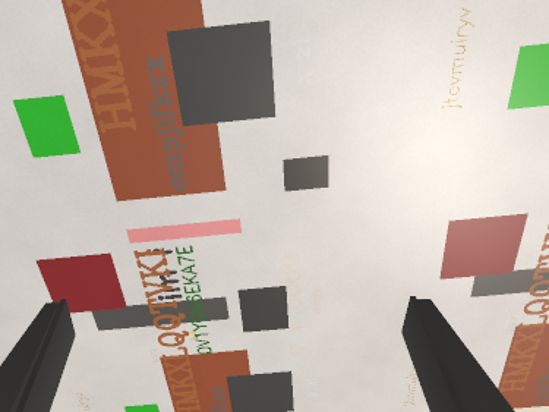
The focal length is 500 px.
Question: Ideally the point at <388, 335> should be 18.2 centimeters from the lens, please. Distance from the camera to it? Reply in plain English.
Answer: Relative to the camera, the point at <388, 335> sits at a depth of 20.8 centimeters.

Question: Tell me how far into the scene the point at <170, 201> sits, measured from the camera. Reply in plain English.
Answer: In camera coordinates, the point at <170, 201> has a depth of 16.4 centimeters.

